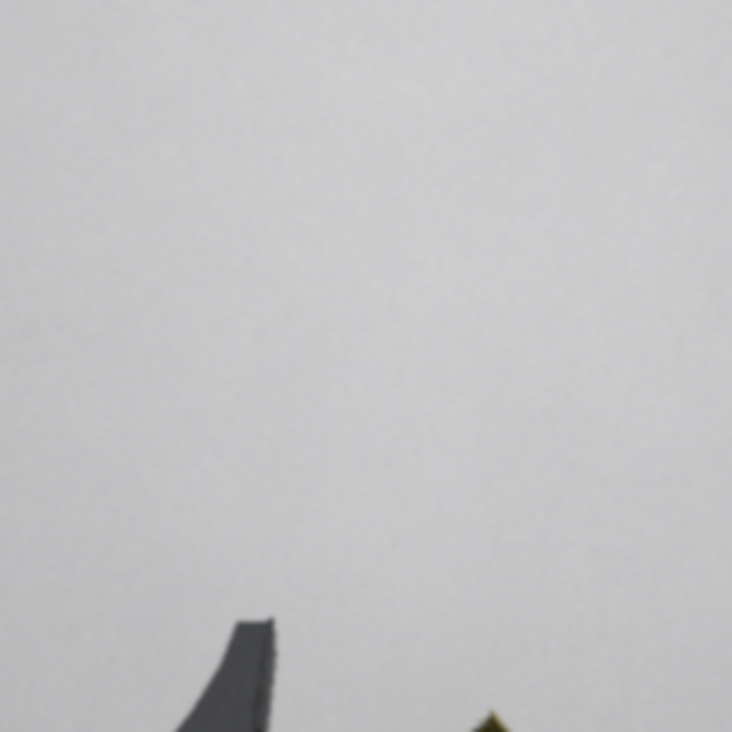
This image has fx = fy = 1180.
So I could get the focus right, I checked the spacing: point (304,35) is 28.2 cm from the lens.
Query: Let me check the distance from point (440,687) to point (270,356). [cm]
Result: 7.6
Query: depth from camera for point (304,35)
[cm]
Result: 28.2
